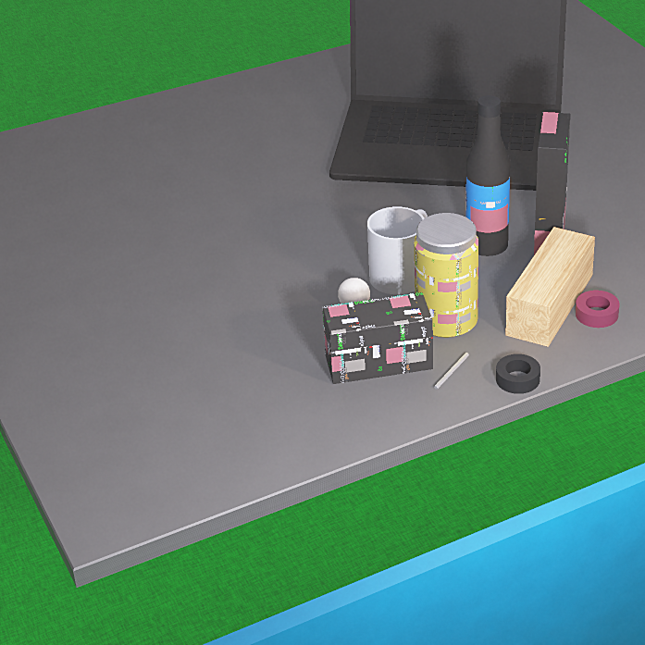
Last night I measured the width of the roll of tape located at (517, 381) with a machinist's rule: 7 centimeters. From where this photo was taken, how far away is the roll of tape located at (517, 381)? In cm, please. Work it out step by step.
True span ≈ 7.0 cm (given)
Opposite edges: (496, 373), (539, 373)
Span in the image = 539 - 496 = 43 px
Focal length ≈ 1540 px
Depth = focal length · true span / span in the image = 1540 · 7.0 / 43 = 250.7 cm
